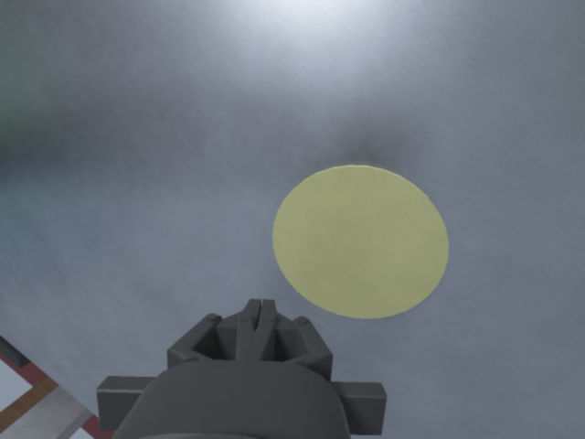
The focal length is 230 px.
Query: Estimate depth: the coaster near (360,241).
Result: roughly 132 mm
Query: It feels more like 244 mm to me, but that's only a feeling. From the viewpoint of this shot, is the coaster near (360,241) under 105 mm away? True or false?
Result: false
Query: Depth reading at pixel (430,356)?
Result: roughly 149 mm
